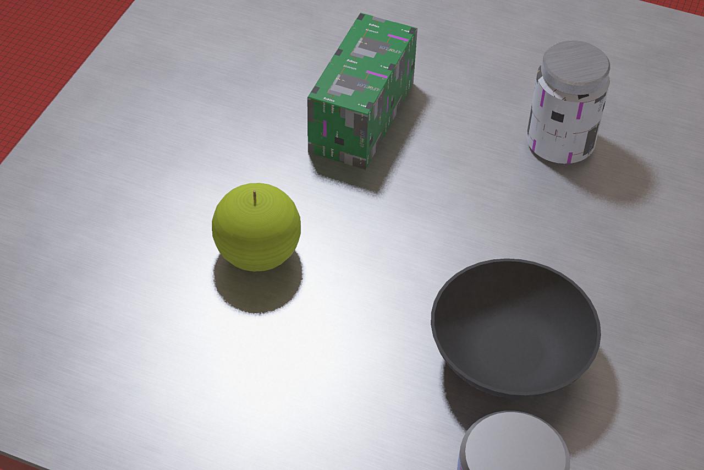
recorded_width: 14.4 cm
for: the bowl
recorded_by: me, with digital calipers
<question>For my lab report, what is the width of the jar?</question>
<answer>6.8 cm</answer>
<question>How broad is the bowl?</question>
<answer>14.4 cm</answer>
